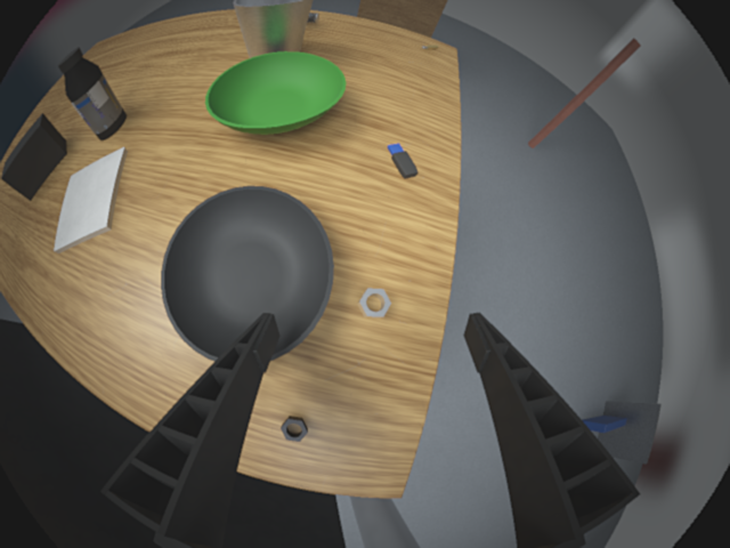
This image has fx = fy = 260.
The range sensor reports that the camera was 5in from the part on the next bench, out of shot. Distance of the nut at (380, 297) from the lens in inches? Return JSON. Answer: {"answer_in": 7.1}
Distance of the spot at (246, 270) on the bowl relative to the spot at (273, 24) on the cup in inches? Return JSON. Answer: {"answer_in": 10}
